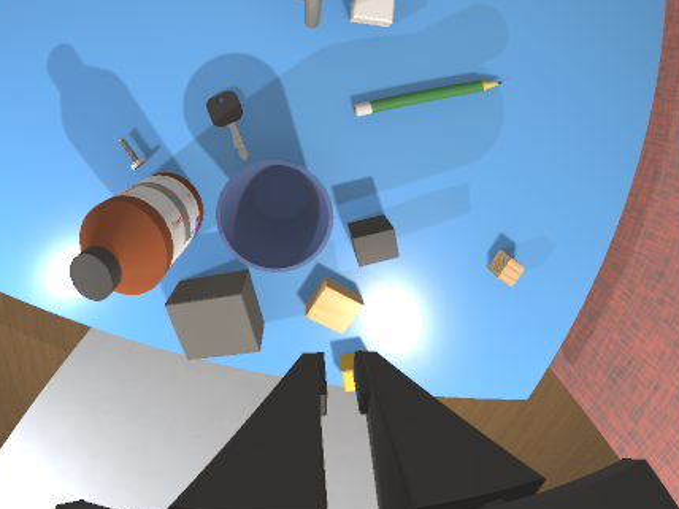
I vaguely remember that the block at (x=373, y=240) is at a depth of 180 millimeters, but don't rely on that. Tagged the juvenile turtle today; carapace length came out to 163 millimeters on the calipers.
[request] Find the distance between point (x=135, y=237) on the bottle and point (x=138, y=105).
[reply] around 142 millimeters
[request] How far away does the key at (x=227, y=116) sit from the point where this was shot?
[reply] around 276 millimeters
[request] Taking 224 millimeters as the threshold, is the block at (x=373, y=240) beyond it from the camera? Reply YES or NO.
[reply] YES
